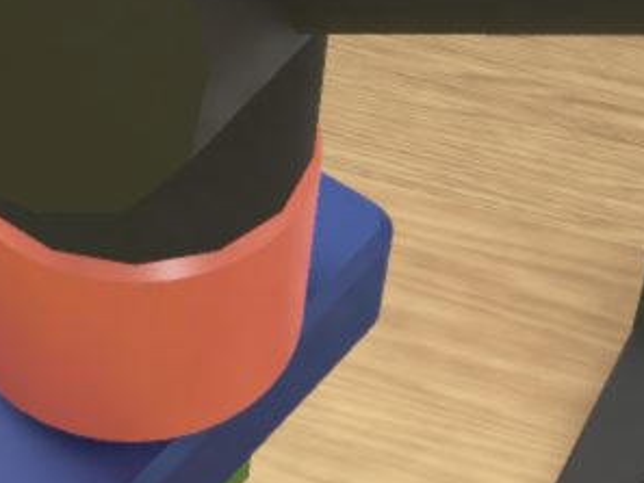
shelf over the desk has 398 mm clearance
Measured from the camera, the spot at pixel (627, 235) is 2166 mm away.
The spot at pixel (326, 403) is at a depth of 929 mm.
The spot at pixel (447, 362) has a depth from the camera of 947 mm.
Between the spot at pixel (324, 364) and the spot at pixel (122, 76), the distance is 165 mm.
